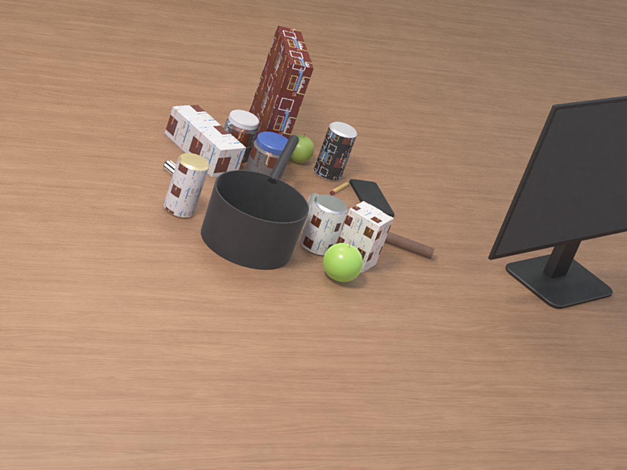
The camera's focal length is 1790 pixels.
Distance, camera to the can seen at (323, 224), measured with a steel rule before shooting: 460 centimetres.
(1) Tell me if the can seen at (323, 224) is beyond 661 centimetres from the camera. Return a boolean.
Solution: False
